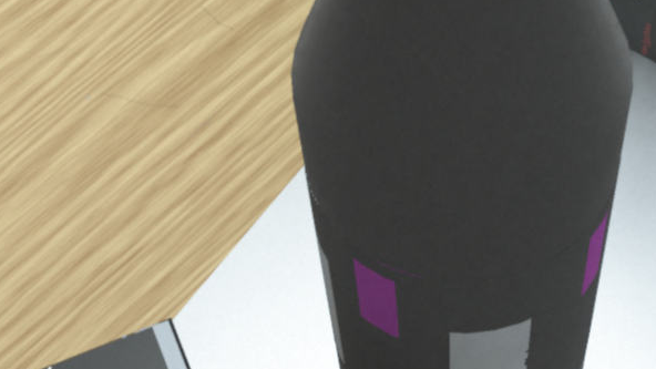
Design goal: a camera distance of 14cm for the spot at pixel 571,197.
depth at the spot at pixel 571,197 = 24cm.
